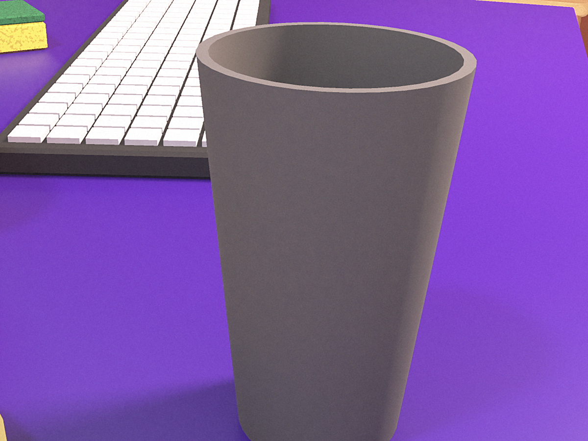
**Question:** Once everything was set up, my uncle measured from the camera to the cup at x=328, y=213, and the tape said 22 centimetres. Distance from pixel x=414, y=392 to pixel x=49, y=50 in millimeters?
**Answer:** The straight-line distance between pixel x=49, y=50 and pixel x=414, y=392 is 532 mm.

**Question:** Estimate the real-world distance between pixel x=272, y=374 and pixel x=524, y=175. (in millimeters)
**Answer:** The distance from pixel x=272, y=374 to pixel x=524, y=175 is 289 mm.

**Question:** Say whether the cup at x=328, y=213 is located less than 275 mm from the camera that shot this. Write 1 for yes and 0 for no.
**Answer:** 1

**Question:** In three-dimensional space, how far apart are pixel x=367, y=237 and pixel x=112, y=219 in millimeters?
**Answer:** The distance from pixel x=367, y=237 to pixel x=112, y=219 is 228 mm.

